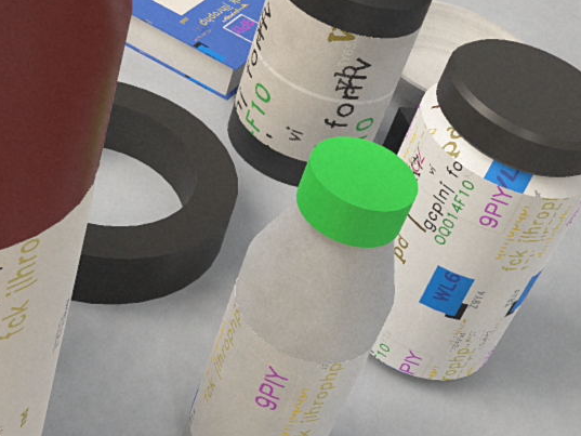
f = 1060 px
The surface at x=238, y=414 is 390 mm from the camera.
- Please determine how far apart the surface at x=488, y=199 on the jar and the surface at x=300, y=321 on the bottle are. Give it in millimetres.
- 115 mm
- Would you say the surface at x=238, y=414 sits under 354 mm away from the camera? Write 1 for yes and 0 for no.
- 0
